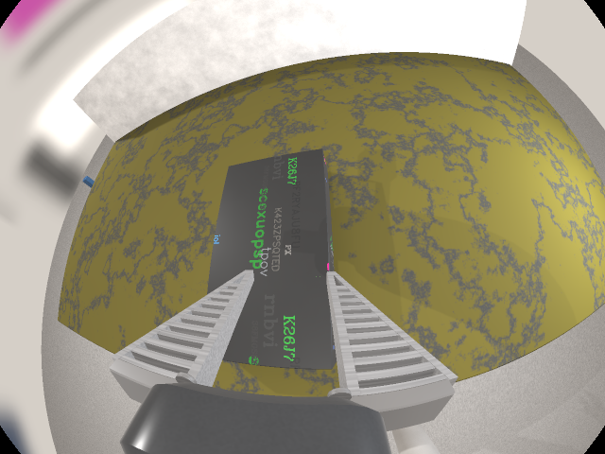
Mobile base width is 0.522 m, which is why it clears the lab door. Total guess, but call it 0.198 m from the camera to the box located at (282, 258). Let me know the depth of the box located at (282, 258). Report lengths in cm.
22.8 cm.
